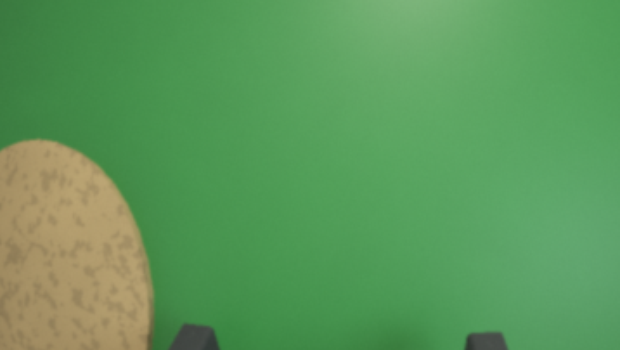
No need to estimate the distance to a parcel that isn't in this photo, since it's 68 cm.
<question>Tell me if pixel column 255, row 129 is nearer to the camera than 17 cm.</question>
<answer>yes</answer>
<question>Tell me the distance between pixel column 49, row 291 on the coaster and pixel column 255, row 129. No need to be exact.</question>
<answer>about 9 cm</answer>
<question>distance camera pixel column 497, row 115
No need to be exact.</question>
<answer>about 12 cm</answer>
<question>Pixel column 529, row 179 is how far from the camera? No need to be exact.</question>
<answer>about 11 cm</answer>
